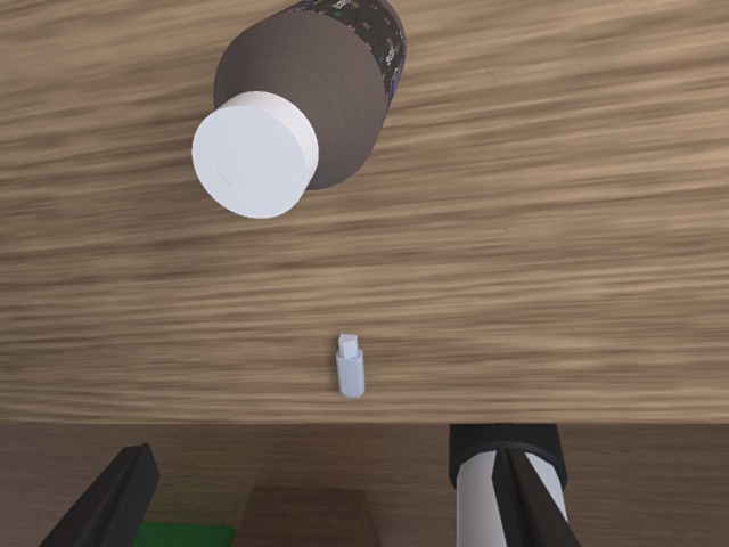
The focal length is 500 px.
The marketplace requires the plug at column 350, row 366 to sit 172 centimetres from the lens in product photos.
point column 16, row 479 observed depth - 224 centimetres.
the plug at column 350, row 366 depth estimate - 36 centimetres.
